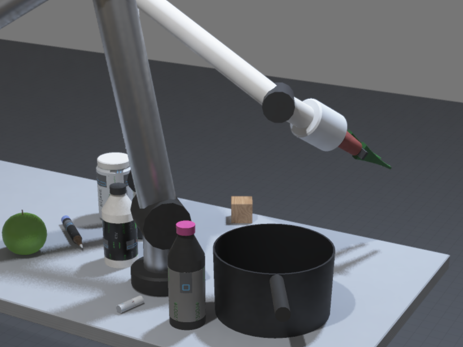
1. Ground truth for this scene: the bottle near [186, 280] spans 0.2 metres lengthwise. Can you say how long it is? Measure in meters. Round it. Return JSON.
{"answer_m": 0.2}
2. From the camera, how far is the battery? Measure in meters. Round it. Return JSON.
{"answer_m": 1.8}
